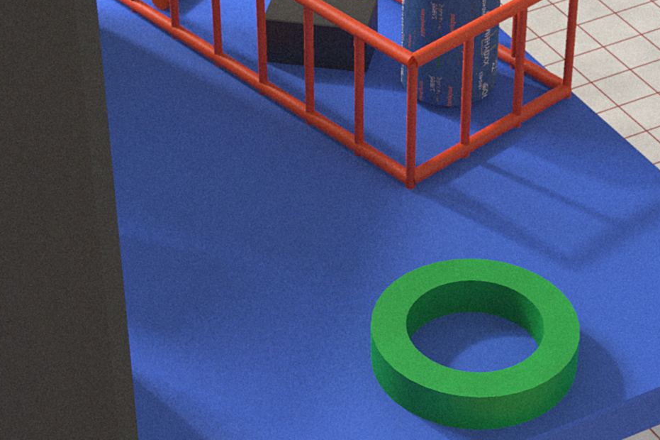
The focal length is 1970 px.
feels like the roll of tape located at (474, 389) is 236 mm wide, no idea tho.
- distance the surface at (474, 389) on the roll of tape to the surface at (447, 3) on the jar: 292 mm
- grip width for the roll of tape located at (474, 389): 113 mm
